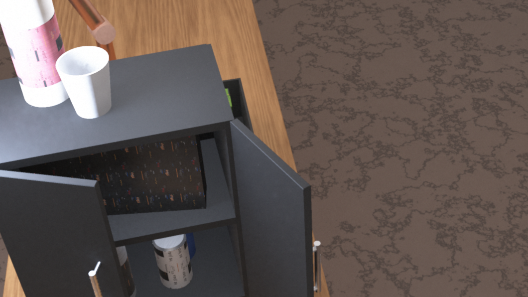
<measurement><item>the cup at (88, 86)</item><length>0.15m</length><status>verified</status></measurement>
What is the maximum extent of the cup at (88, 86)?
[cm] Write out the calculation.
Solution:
True size: about 15.0 cm (given)
So the length is 15.0 cm.
